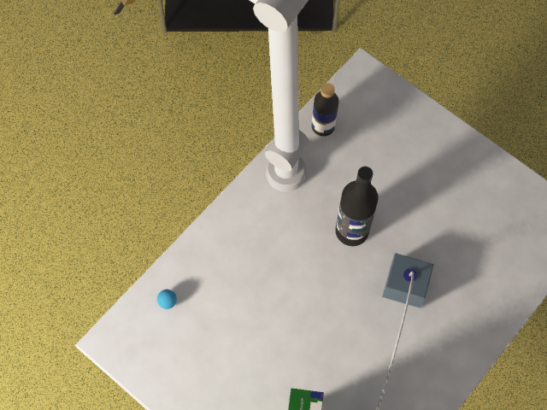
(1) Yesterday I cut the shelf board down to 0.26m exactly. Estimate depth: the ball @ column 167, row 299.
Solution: 2.12m
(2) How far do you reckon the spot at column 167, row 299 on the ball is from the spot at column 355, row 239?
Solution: 0.43m
